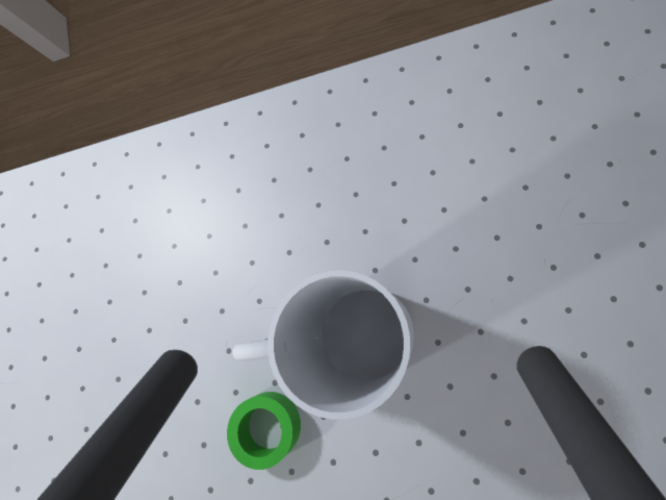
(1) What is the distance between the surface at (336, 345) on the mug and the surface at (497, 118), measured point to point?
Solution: About 216mm, straight-line.
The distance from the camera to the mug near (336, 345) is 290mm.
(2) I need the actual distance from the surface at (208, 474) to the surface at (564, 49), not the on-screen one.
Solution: It comes to 427mm.
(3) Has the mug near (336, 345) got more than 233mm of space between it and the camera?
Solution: yes
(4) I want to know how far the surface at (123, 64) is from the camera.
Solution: Depth: 1311mm.
